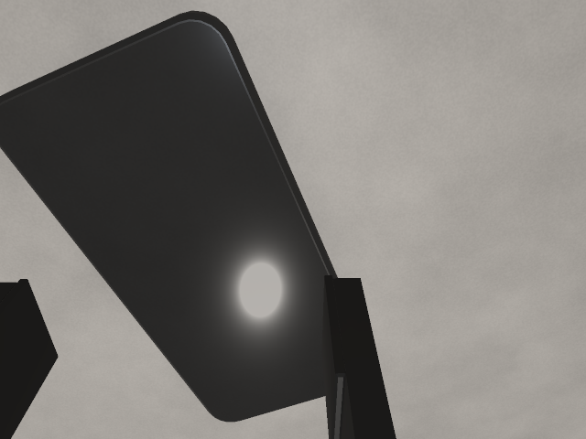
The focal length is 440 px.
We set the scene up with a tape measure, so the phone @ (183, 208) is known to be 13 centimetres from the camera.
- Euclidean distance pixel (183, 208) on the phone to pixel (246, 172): 2 centimetres
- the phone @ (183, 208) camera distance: 13 centimetres
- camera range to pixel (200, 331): 16 centimetres
